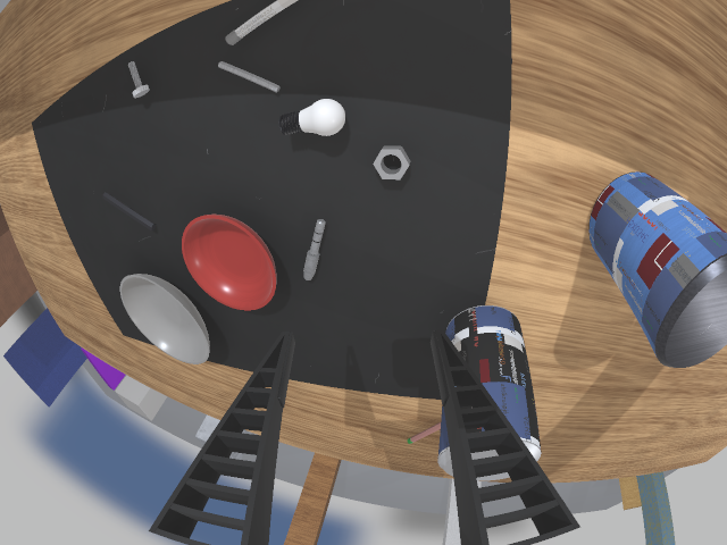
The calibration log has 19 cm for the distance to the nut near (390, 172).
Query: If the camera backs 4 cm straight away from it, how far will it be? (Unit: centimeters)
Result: 23
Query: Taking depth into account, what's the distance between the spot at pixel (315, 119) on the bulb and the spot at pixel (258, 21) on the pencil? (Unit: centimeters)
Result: 8
